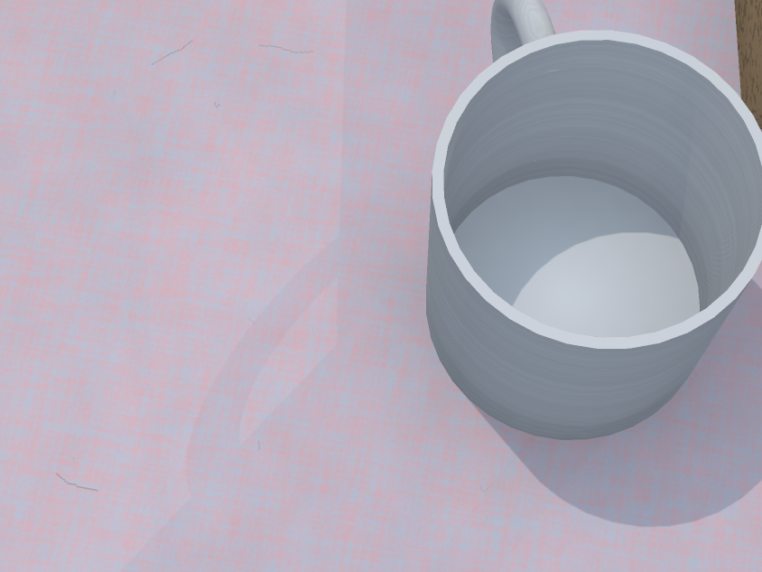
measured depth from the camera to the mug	20.1 inches
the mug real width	3.3 inches
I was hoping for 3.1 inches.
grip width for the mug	3.3 inches
